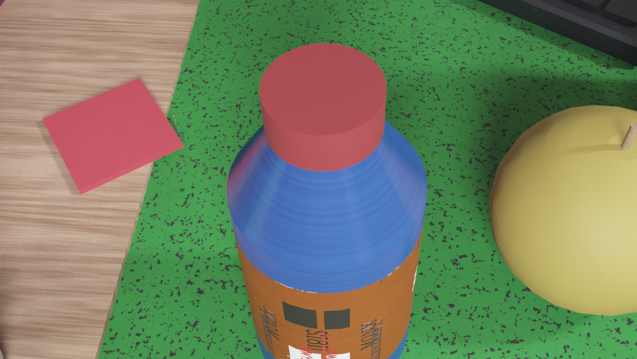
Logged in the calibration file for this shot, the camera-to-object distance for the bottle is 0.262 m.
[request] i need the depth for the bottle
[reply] 0.262 m
